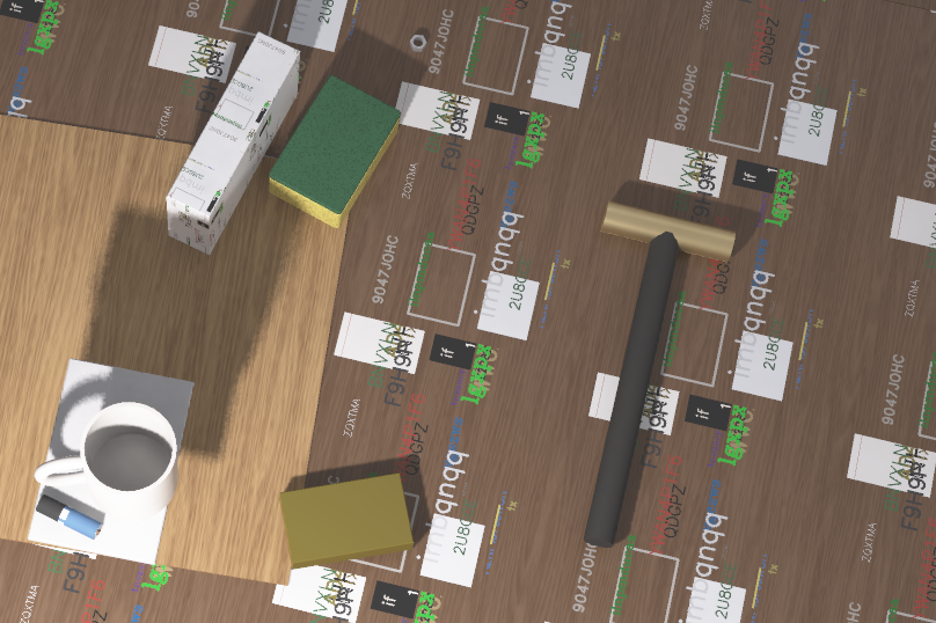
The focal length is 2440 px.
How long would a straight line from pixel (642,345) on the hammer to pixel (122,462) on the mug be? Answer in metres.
0.47
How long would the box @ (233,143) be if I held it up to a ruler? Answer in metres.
0.19
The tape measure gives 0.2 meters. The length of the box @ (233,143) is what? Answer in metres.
0.2
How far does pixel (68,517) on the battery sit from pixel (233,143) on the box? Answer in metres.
0.39
